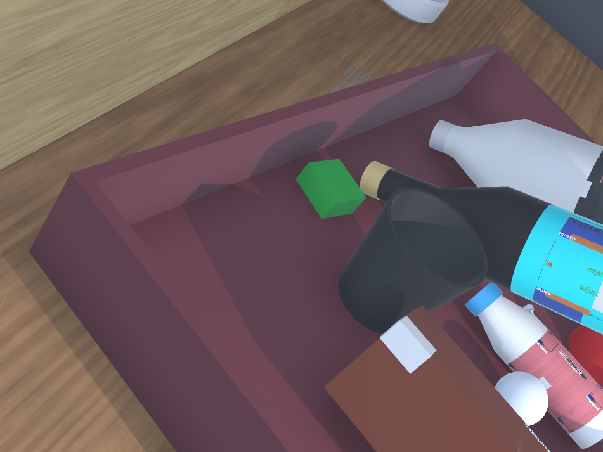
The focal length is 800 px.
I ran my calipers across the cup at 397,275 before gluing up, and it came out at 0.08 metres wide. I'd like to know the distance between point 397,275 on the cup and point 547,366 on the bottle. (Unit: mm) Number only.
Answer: 168
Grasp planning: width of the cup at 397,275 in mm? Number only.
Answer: 80
